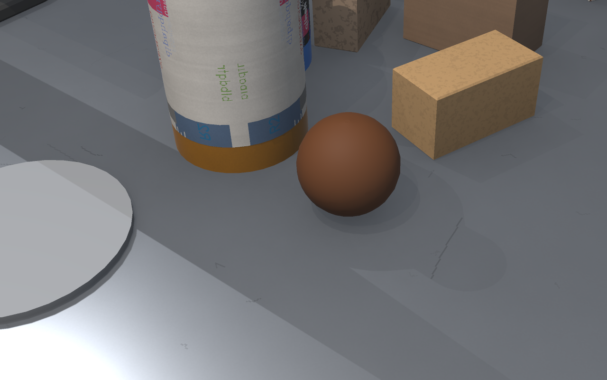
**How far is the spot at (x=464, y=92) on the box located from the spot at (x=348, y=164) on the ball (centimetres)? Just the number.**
7.6

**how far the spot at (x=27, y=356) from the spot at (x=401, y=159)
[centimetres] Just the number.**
18.4

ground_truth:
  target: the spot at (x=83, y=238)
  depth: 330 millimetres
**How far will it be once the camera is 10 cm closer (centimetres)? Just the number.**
23

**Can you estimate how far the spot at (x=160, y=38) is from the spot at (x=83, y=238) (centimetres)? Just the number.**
9

